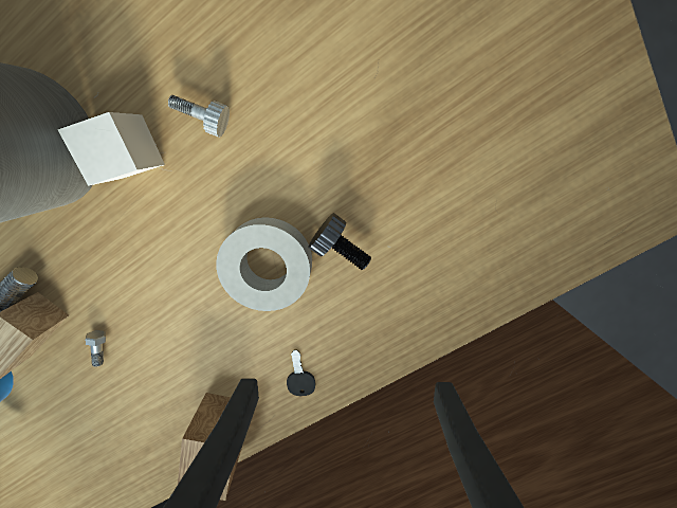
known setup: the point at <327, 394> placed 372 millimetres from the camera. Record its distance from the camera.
372 millimetres

